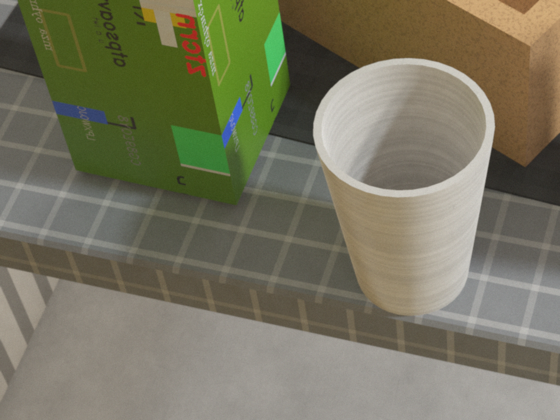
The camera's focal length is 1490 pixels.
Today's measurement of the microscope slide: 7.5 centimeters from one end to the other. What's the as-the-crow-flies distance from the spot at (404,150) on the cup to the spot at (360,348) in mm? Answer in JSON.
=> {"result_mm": 957}
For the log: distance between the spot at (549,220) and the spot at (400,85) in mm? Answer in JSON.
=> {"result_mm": 100}
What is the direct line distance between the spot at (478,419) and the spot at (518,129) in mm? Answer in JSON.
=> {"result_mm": 887}
